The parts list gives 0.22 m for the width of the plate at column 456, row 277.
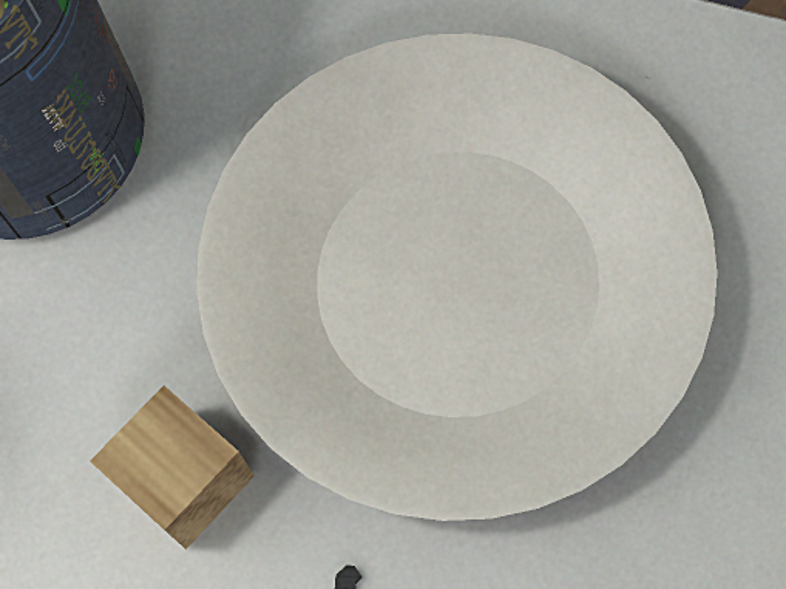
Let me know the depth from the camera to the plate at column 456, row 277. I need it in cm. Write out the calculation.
Actual size ≈ 22.0 cm (your figure)
Edges: (198, 277), (715, 277)
Apparent size = 715 - 198 = 517 px
Focal length ≈ 1430 px
Depth = focal length * actual size / apparent size = 1430 * 22.0 / 517 = 60.9 cm
